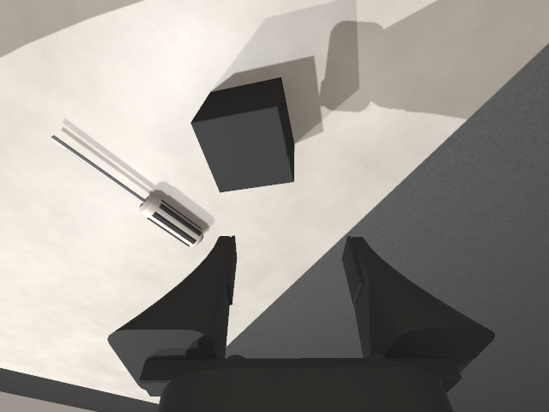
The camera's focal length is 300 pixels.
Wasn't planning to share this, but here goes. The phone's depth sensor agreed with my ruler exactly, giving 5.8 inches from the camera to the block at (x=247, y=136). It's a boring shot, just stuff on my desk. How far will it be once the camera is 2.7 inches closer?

3.1 inches

